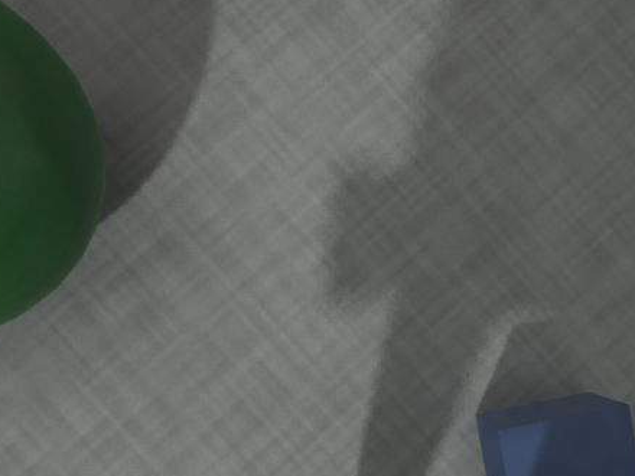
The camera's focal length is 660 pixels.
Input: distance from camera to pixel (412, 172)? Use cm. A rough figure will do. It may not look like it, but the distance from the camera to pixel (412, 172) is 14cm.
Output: 14cm
